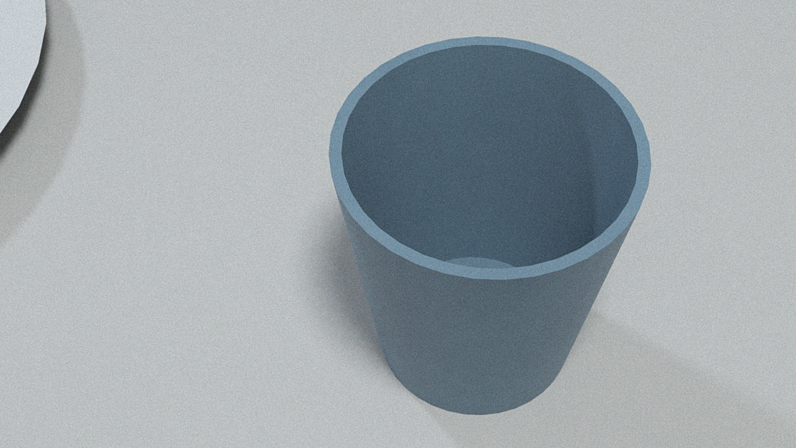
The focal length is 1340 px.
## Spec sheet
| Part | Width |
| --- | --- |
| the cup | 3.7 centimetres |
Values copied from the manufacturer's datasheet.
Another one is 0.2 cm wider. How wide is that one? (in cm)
3.9

